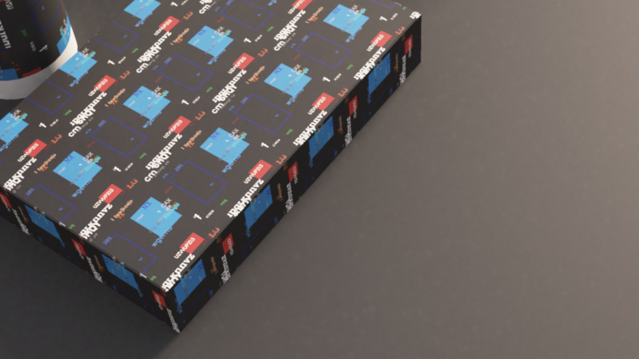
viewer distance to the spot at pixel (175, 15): 0.59 meters
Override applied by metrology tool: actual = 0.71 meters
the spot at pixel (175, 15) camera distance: 0.71 meters
